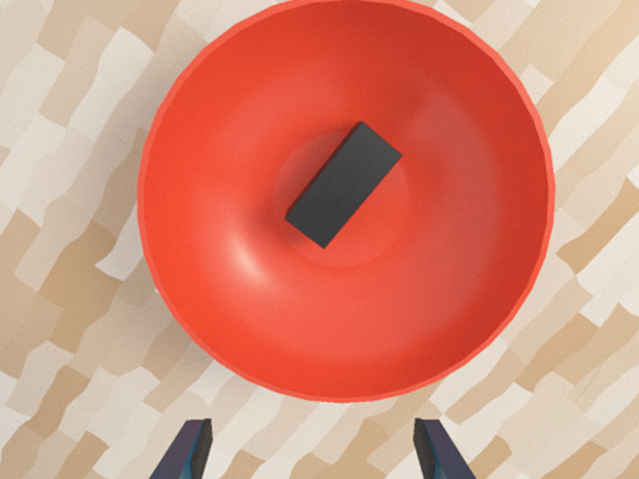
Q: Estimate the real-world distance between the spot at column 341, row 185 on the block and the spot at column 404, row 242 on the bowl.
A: around 2.2 inches
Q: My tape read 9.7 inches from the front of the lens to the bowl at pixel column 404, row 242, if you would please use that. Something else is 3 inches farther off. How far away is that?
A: 12.7 inches
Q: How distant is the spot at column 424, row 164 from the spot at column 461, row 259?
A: around 2.1 inches
